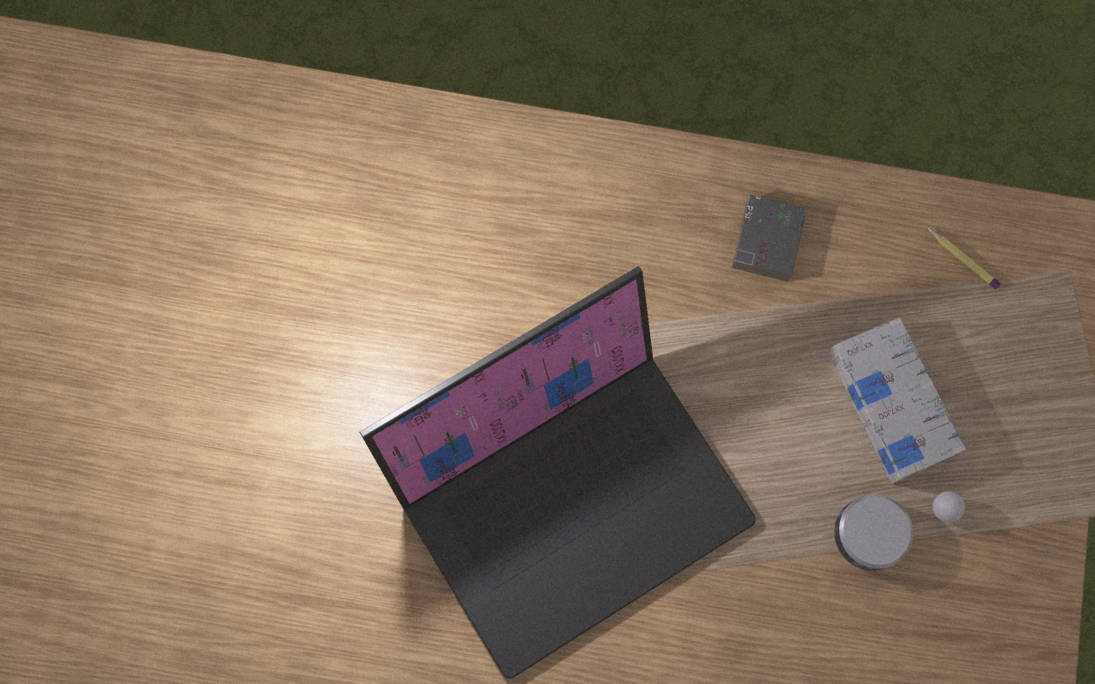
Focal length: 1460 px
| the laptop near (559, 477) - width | 0.34 m |
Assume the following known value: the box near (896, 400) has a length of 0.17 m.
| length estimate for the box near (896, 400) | 0.17 m |
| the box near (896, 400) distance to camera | 1.68 m |
